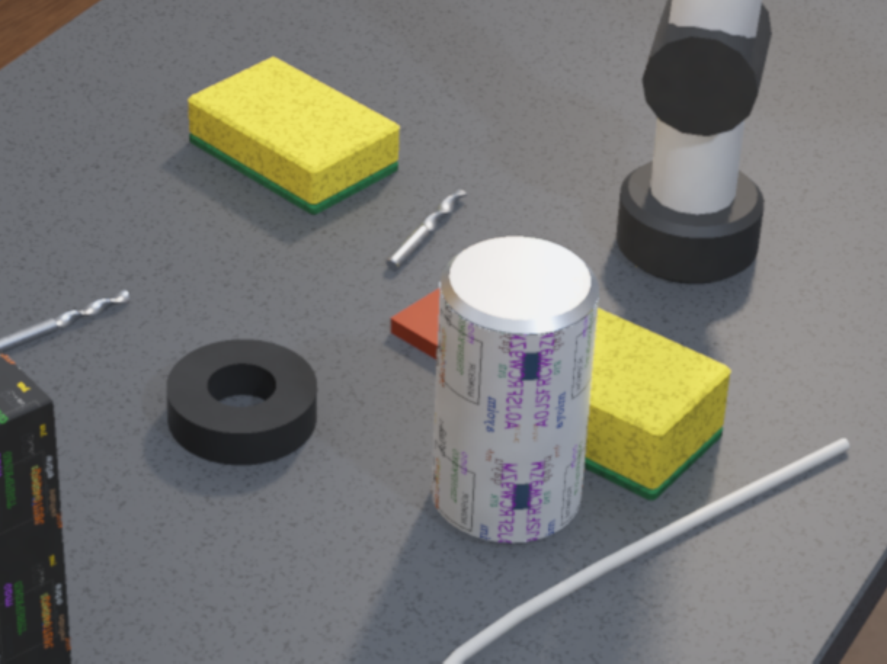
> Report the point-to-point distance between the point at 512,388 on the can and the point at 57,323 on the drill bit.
I'd say 0.271 m.
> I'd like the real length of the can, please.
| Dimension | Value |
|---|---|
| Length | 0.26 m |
It's 0.26 m long.
